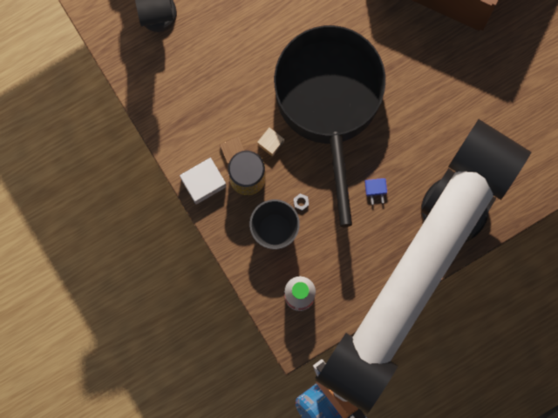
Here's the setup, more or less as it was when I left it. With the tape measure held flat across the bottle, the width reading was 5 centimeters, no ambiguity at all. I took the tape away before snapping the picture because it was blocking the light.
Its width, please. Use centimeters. 5
